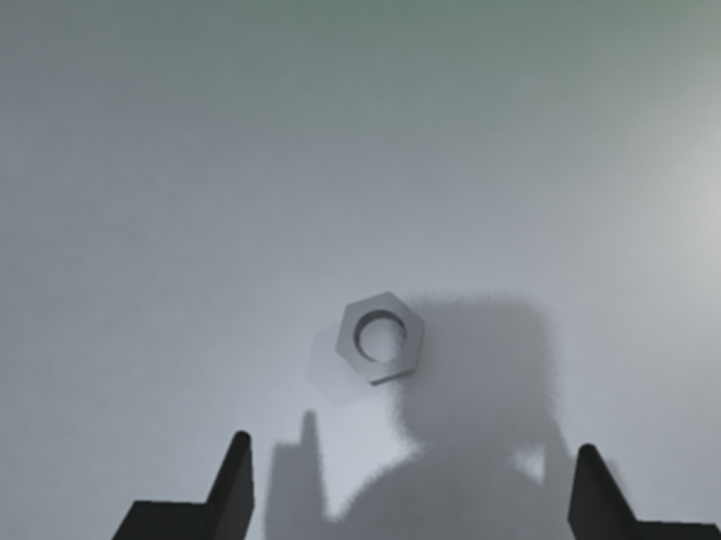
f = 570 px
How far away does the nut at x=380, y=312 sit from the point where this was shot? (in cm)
18.5 cm.
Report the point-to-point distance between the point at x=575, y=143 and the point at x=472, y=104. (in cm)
4 cm.
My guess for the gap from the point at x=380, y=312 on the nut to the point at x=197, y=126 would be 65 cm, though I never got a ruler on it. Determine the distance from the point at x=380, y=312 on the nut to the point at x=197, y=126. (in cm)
10.8 cm.
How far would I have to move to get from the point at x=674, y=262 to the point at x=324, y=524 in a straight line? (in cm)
14.1 cm.
